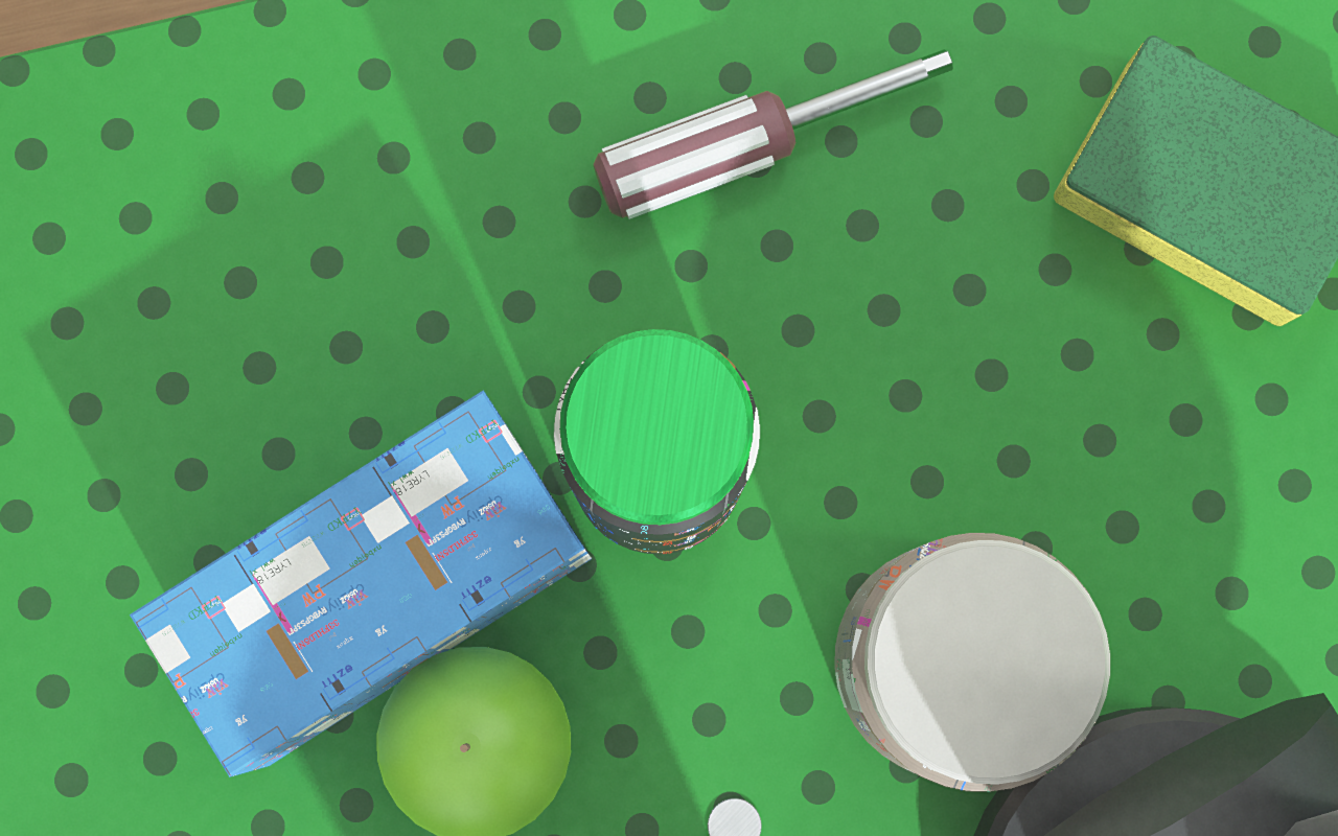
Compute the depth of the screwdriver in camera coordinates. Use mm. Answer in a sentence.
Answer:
The camera sees the screwdriver at a depth of 775 millimetres.
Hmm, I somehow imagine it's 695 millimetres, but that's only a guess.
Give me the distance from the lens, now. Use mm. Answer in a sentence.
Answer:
The depth of the screwdriver is 775 millimetres.
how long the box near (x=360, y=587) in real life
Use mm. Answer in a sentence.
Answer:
Along its longest axis, the box near (x=360, y=587) measures 133 millimetres.
